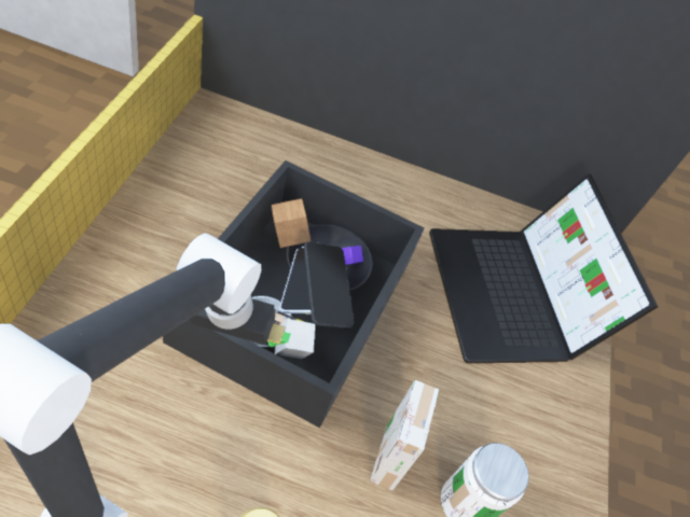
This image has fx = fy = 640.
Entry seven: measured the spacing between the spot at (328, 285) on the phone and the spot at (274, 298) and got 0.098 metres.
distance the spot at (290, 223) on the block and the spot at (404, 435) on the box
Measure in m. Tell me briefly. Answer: 0.384 metres
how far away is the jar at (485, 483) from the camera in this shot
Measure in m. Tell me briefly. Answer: Depth: 0.74 metres.
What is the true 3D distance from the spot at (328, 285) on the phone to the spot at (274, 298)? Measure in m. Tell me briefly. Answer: 0.098 metres
